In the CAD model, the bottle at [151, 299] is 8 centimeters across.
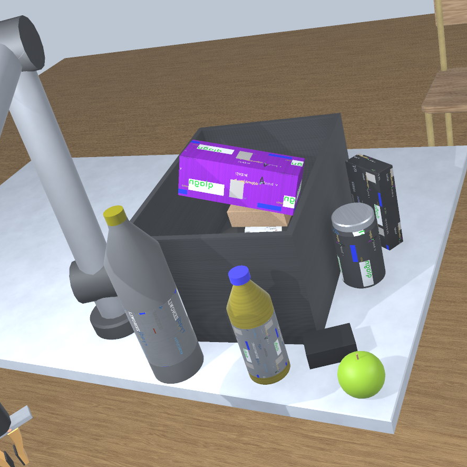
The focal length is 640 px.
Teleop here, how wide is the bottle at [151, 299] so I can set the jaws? 8 centimeters
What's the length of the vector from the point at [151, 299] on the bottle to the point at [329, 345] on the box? approximately 26.4 centimeters
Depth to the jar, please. approximately 101 centimeters
